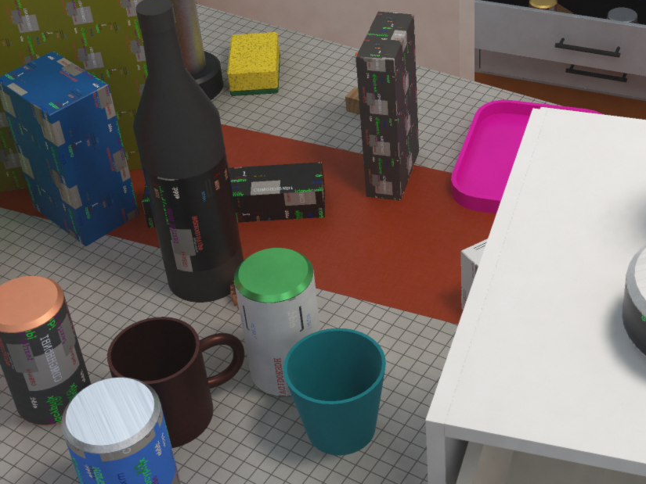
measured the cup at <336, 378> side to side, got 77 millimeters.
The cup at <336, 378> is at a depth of 1009 millimeters.
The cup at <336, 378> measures 77 millimeters across.
